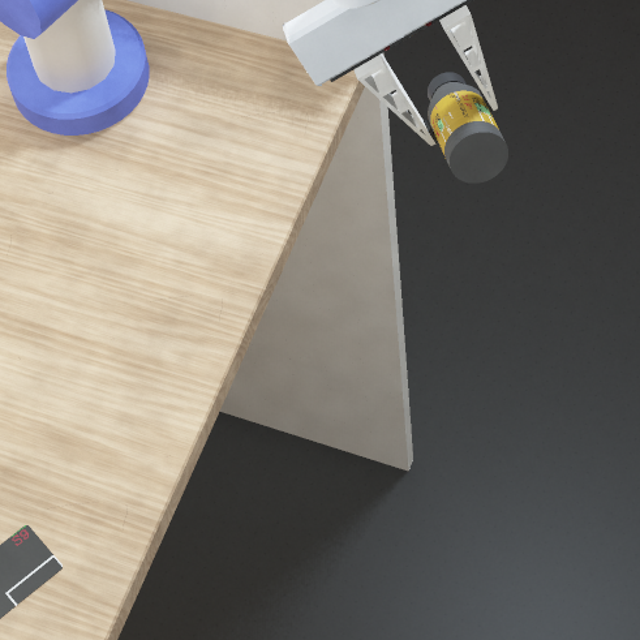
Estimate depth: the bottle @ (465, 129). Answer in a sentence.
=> The bottle @ (465, 129) sits 1.34 meters from the camera.
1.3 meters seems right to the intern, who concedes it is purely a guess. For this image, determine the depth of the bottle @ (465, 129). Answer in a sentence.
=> The distance from the camera to the bottle @ (465, 129) is 1.34 meters.
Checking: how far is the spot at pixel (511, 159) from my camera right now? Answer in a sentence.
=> The camera is separated from the spot at pixel (511, 159) by 2.9 meters.
